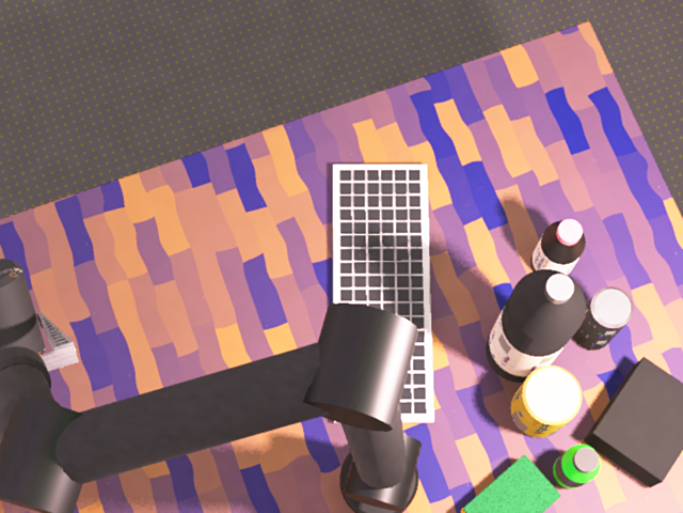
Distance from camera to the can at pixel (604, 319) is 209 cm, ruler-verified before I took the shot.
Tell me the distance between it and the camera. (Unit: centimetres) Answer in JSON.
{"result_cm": 209}
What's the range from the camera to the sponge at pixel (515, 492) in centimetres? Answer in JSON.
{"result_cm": 213.1}
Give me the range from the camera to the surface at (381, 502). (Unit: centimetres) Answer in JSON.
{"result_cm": 198.6}
